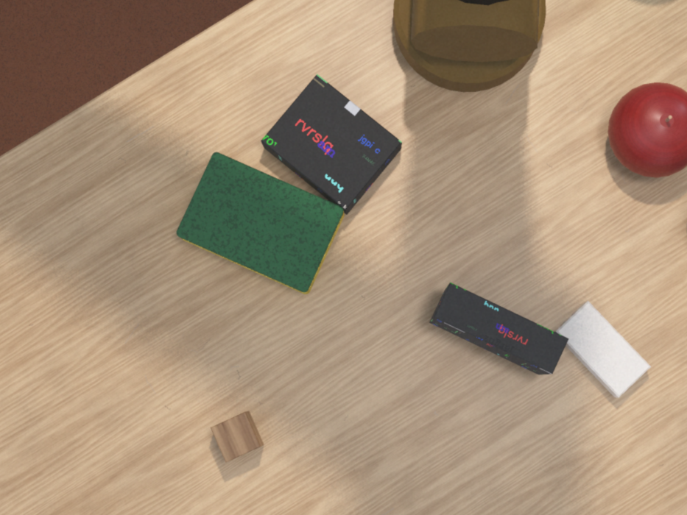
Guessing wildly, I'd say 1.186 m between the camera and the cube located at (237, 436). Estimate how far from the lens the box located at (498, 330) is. 0.828 m
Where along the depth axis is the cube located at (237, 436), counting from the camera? 0.87 m
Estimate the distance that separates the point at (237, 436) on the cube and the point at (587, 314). 0.276 m
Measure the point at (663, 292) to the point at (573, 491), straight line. 0.167 m
